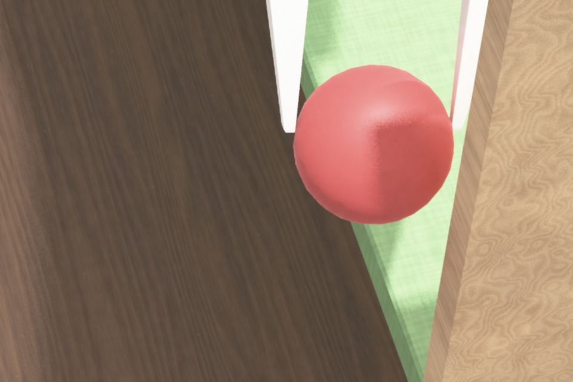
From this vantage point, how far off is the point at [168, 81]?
I'd say 234.4 centimeters.

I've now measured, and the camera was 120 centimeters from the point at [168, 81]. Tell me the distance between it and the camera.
The depth is 120 centimeters.

